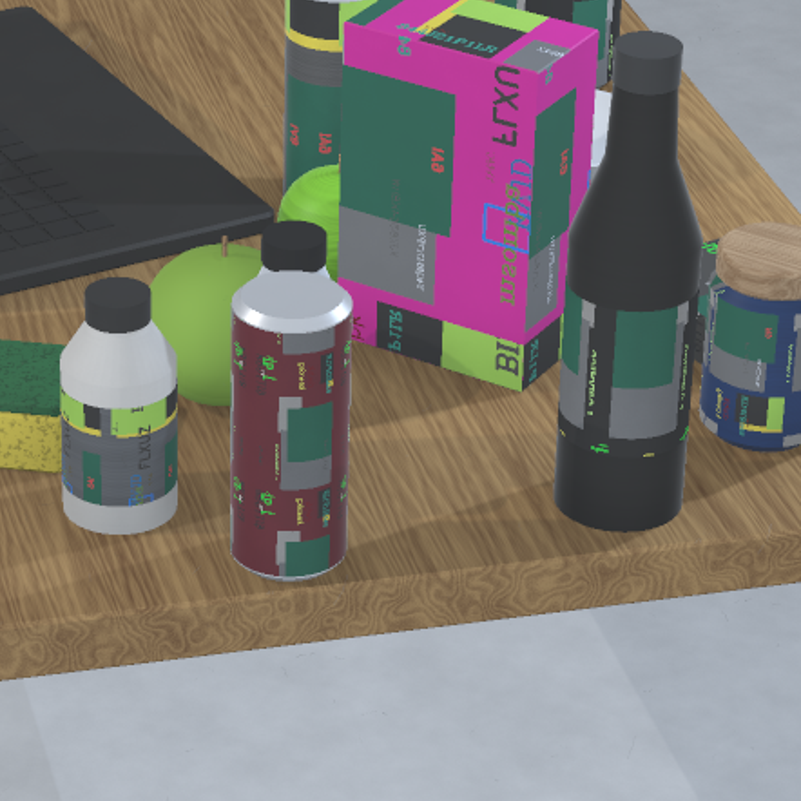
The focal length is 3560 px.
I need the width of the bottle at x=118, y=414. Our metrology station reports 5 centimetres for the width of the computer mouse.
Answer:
5 centimetres.
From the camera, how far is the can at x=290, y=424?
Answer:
156 centimetres.
